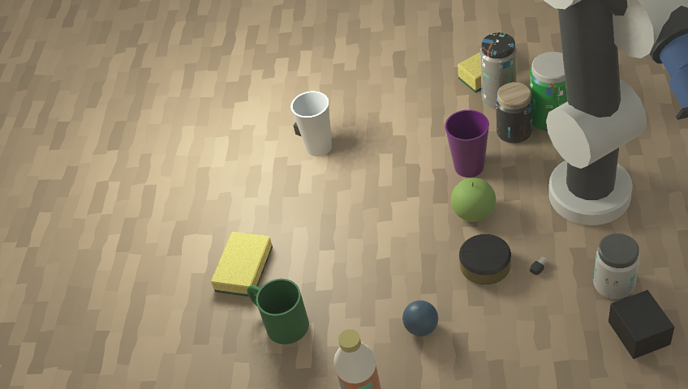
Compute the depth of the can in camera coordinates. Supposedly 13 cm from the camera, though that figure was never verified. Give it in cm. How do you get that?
Actual span ≈ 8.3 cm
Edge pixels: (459, 259), (510, 259)
Apparent span = 510 − 459 = 51 px
Focal length ≈ 940 px
Depth = focal length × actual span / apparent span = 940 × 8.3 / 51 = 153.0 cm
